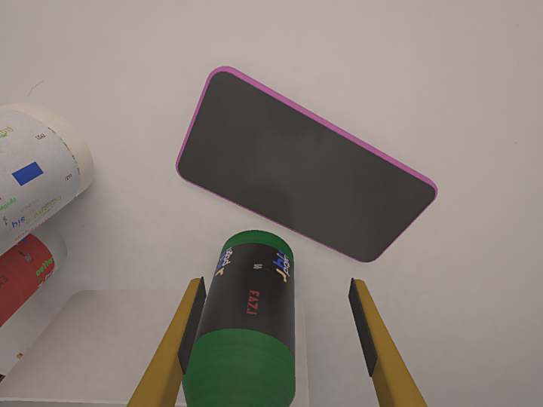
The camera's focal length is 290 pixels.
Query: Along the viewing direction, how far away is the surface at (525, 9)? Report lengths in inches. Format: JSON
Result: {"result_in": 5.4}
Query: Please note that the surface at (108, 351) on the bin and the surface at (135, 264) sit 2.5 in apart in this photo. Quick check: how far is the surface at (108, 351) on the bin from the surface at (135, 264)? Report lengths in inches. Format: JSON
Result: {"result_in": 2.5}
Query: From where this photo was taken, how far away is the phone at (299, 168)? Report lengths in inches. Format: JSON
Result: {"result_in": 7}
